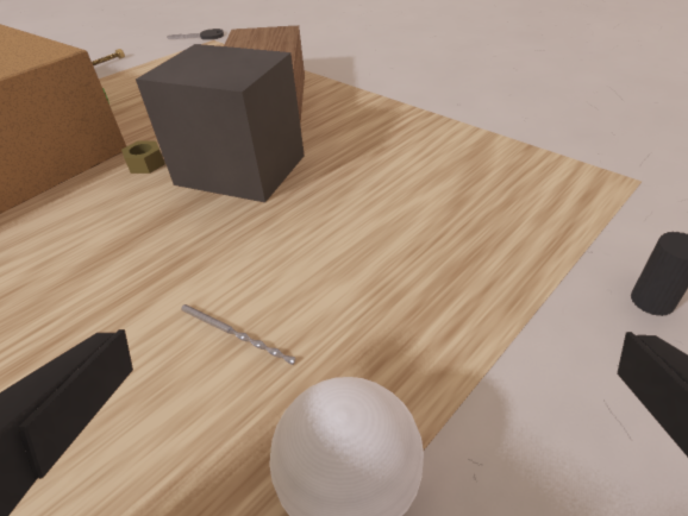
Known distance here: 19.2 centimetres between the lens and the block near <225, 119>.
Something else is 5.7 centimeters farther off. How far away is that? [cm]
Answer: 24.9 centimeters
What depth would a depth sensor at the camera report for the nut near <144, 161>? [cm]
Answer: 23.4 centimeters
